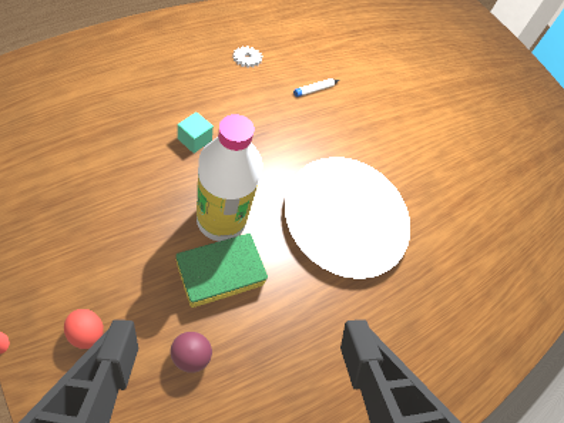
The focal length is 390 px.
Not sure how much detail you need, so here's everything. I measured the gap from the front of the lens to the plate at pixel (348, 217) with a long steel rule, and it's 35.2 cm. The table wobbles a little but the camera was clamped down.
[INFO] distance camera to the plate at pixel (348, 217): 35.2 cm
